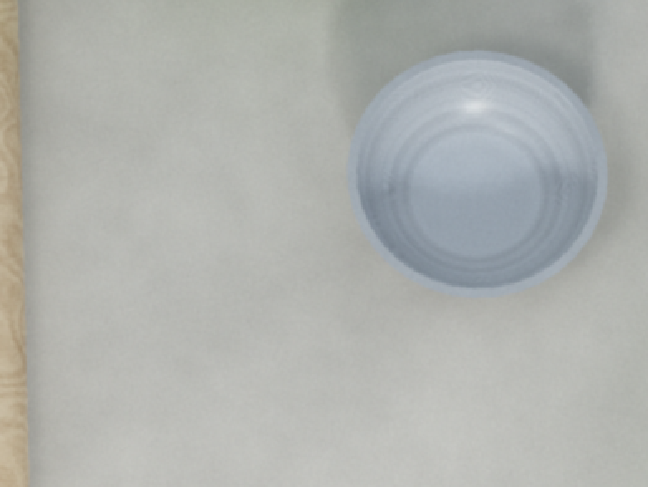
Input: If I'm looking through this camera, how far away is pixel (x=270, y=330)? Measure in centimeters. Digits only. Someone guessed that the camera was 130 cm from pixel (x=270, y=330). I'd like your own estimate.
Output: 118.8
